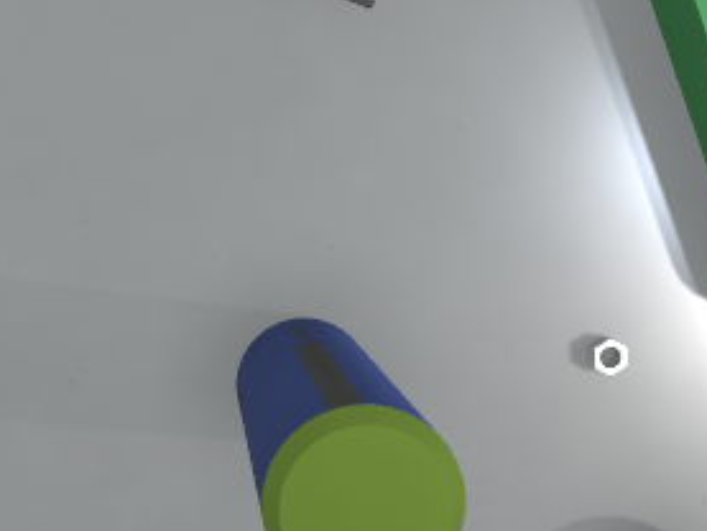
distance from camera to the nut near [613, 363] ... 0.387 metres
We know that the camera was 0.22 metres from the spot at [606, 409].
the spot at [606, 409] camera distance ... 0.22 metres
